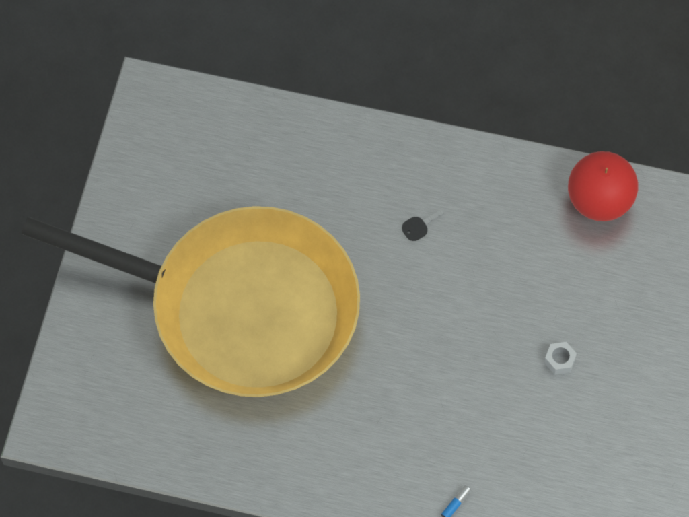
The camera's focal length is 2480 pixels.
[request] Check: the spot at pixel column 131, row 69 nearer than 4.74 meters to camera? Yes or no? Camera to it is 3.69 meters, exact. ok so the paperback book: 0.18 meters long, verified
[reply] yes
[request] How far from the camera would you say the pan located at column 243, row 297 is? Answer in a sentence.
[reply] The pan located at column 243, row 297 sits 3.54 meters from the camera.
